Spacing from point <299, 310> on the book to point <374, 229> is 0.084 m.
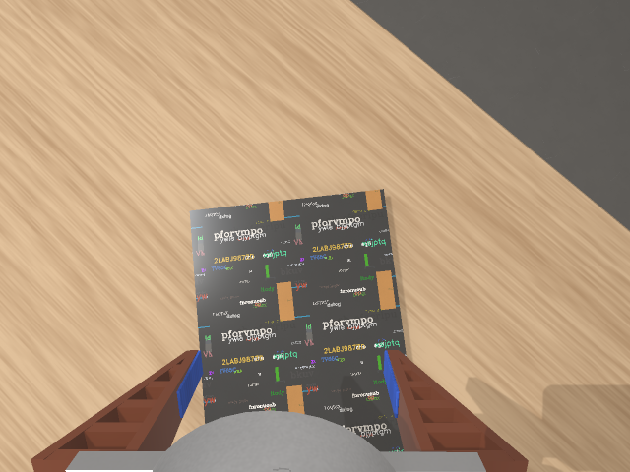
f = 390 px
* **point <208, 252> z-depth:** 0.299 m
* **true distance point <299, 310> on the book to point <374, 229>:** 0.084 m
